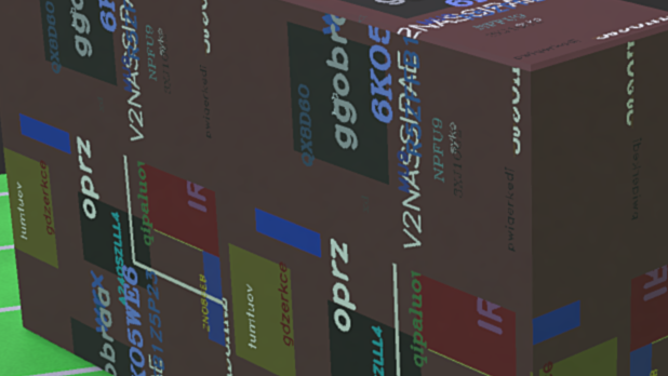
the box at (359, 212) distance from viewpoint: 37.3 cm
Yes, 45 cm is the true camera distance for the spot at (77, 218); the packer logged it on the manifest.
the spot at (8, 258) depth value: 52.4 cm
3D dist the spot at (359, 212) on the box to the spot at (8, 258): 17.4 cm
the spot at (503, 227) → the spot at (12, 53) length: 15 cm
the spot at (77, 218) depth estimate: 45 cm
